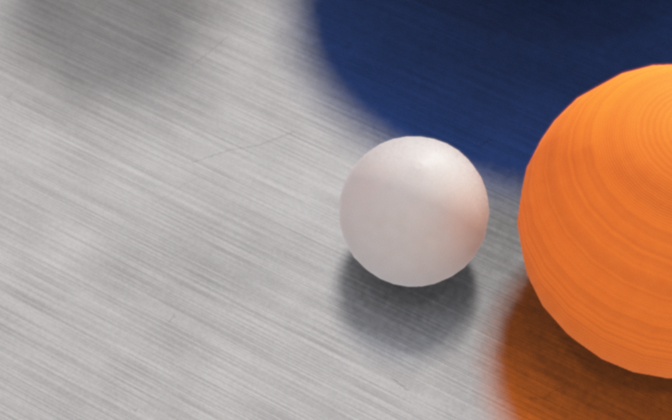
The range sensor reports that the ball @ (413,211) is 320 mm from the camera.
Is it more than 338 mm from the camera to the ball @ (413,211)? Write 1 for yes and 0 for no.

0

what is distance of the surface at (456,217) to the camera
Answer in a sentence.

The scene depth at the surface at (456,217) is 322 mm.

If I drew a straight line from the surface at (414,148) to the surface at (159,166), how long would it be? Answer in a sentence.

Going straight from the surface at (414,148) to the surface at (159,166) covers 71 mm.

